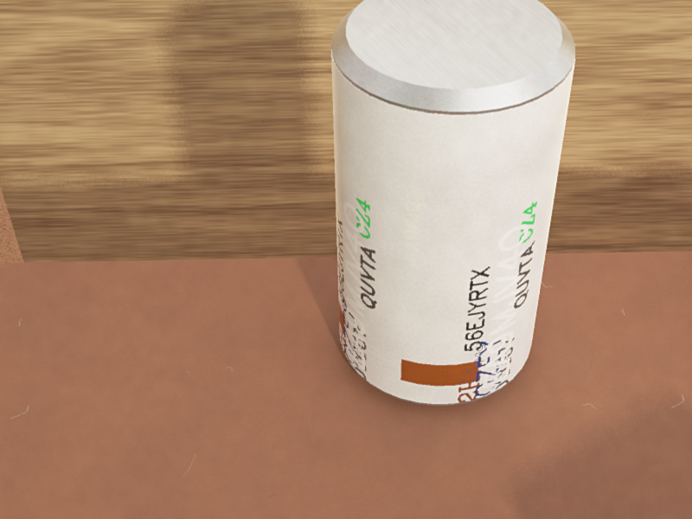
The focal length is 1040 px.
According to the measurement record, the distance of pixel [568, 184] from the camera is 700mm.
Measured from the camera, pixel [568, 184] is 700mm away.
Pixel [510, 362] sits 333mm from the camera.
